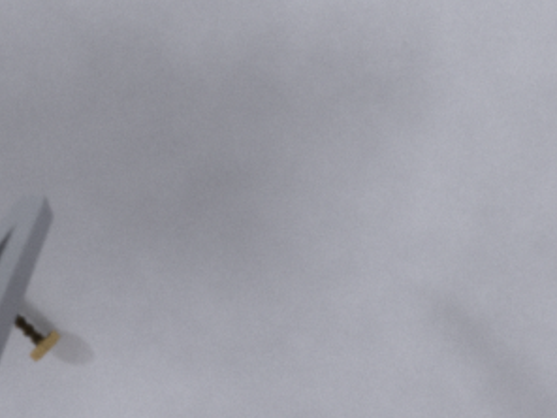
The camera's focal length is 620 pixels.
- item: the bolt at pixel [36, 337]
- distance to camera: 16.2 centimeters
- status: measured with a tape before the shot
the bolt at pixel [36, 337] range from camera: 16.2 centimeters.
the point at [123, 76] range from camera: 14.8 centimeters.
